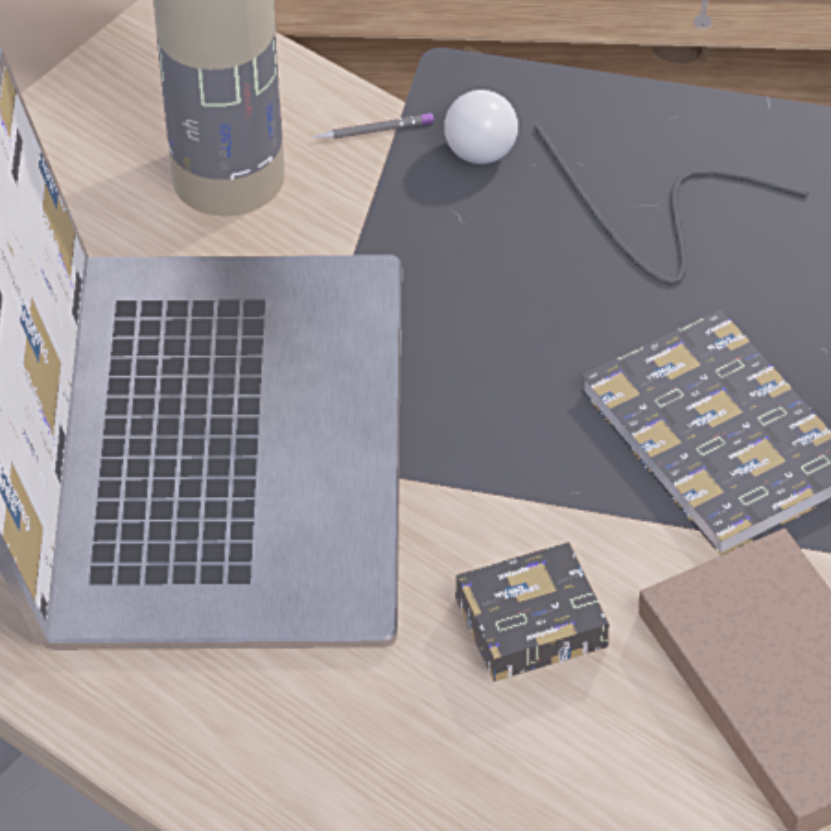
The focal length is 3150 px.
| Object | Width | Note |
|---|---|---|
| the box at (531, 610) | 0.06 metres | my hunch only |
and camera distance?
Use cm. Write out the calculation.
Real size ≈ 8.7 cm
Edges: (470, 629), (592, 592)
Apparent size = √((592 - 470)² + (629 - 592)²) = 127 px
Distance from the camera = focal length × real size / apparent size = 3150 × 8.7 / 127 = 215.8 cm
